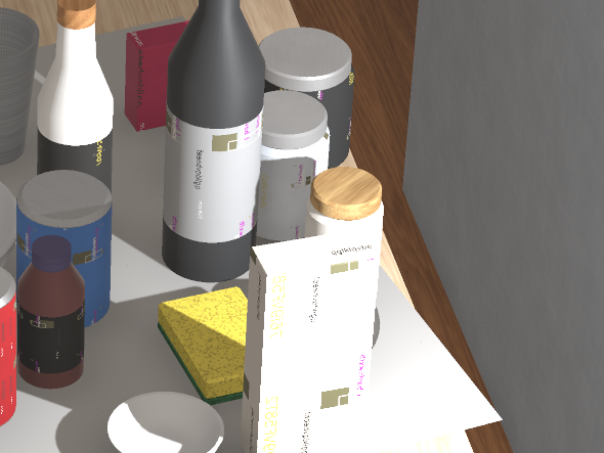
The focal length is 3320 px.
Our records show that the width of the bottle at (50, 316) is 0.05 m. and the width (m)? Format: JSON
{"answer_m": 0.05}
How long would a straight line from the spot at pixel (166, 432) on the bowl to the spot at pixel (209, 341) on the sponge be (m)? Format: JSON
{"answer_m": 0.09}
